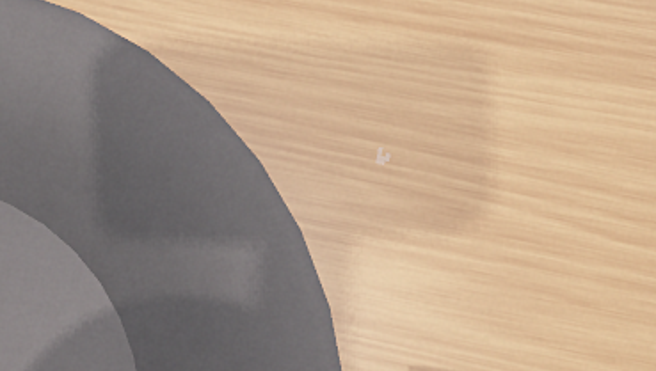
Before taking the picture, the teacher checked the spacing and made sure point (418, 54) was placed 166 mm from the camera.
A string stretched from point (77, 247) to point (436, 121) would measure 66 mm.
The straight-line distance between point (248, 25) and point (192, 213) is 39 mm.
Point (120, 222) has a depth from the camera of 144 mm.
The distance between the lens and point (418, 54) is 166 mm.
